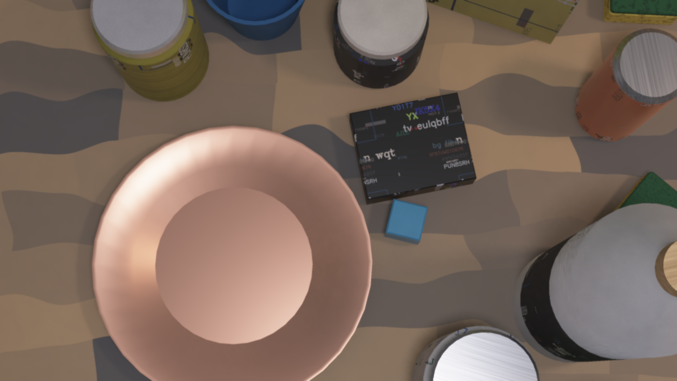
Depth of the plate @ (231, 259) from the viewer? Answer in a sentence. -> The plate @ (231, 259) is at a depth of 0.9 metres.
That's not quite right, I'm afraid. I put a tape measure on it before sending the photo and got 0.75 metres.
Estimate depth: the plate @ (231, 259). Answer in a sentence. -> Measured from the camera, the plate @ (231, 259) is 0.75 metres away.
